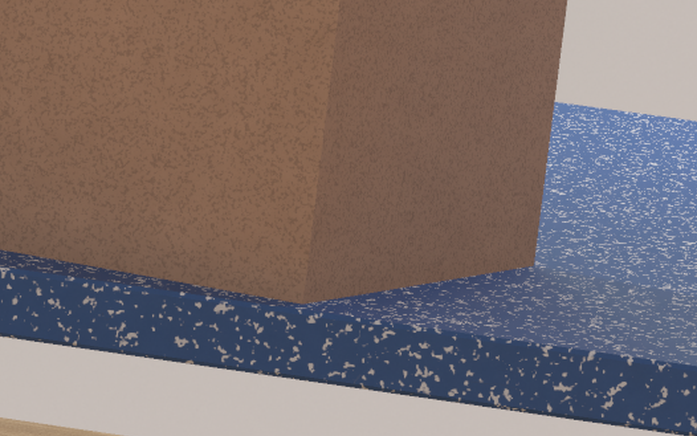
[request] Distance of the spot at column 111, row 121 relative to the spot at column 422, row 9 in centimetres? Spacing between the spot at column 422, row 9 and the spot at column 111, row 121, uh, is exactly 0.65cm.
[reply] 0.65cm can't be right. It looks like about 15cm.
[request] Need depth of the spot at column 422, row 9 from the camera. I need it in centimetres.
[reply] 279cm
